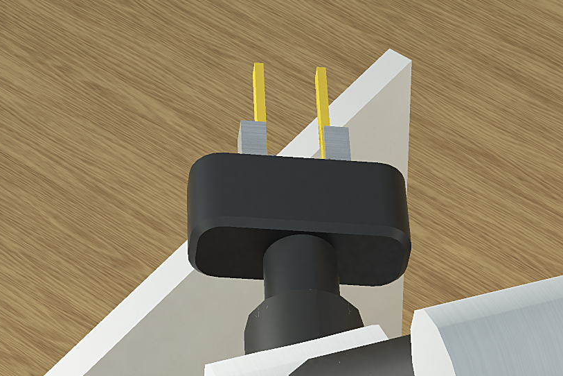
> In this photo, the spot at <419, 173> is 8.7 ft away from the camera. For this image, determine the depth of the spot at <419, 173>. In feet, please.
8.7 ft
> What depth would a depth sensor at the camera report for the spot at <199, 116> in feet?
about 8.9 ft
